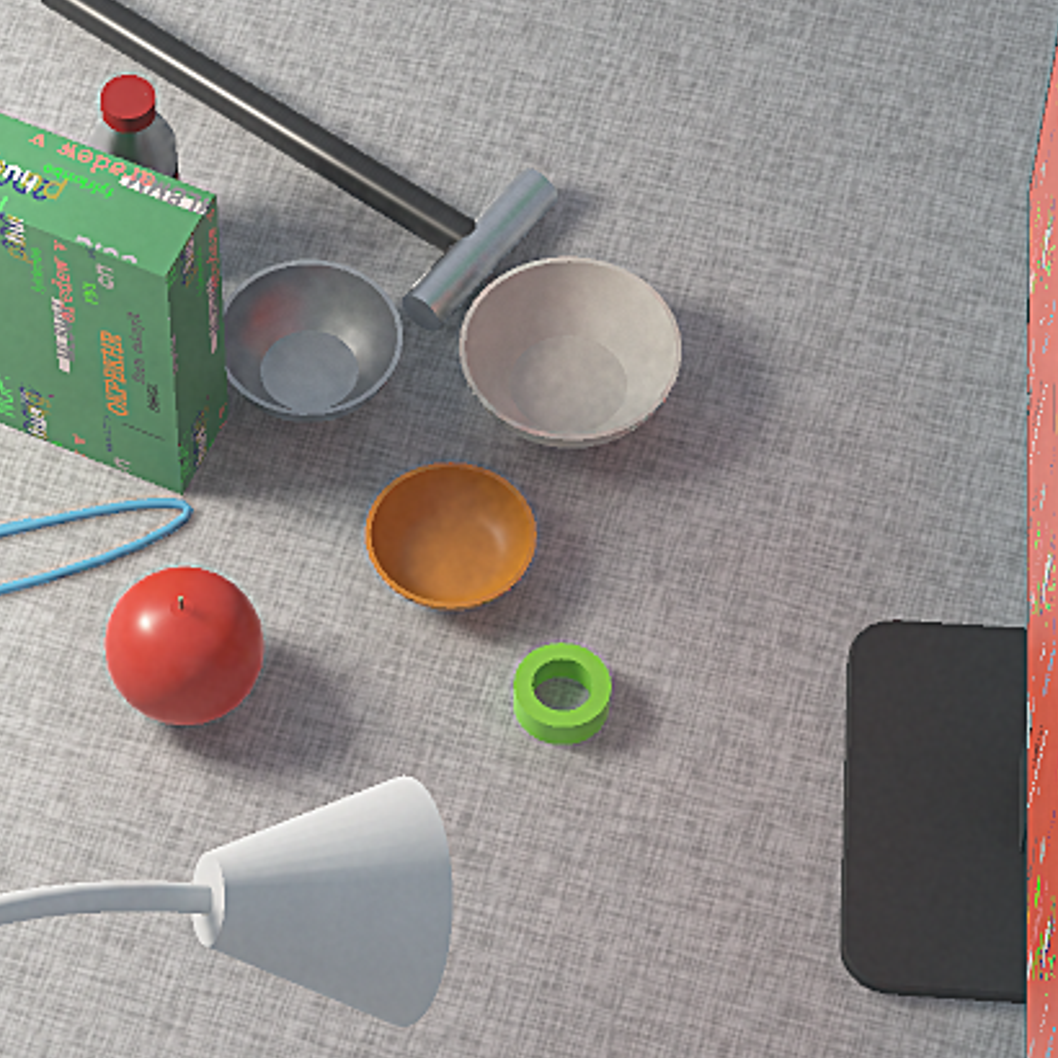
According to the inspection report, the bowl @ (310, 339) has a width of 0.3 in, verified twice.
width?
About 0.3 ft, going by the photo. Is 0.3 in a typo?
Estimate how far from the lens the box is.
~8.1 ft.
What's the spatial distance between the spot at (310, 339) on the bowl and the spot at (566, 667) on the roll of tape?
~0.8 ft.
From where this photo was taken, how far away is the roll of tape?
~8.3 ft.
